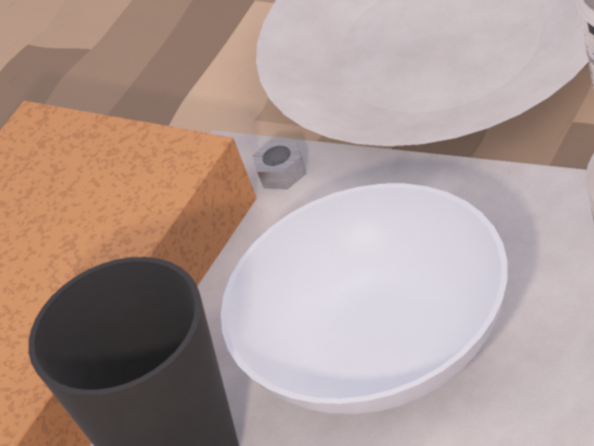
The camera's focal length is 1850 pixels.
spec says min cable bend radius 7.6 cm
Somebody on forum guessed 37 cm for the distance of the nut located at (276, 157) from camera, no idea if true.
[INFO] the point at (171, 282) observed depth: 86 cm.
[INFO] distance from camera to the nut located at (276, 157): 104 cm.
